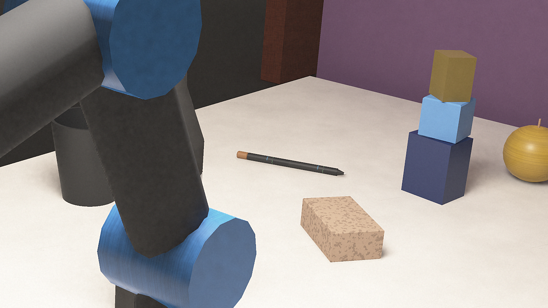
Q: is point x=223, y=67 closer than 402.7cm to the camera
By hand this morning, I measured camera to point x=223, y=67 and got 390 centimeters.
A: Yes.
